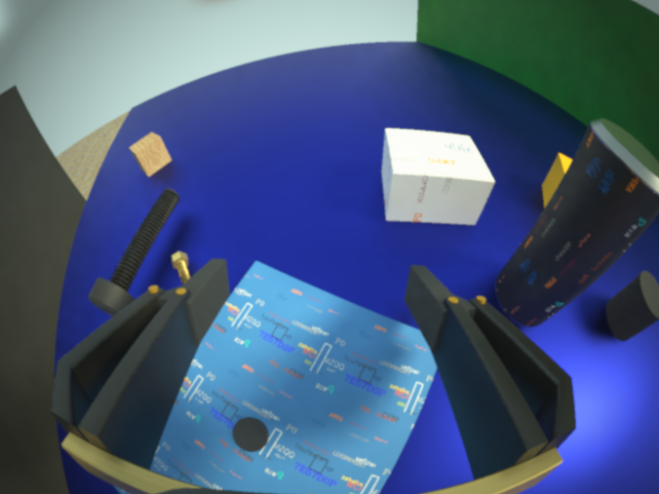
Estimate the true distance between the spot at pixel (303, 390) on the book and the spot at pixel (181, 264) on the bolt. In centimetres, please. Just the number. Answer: 13.1
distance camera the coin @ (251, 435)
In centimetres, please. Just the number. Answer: 11.2
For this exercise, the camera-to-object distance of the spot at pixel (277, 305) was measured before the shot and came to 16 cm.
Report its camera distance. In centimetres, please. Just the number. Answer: 16
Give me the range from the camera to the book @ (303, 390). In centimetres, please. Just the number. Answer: 12.8
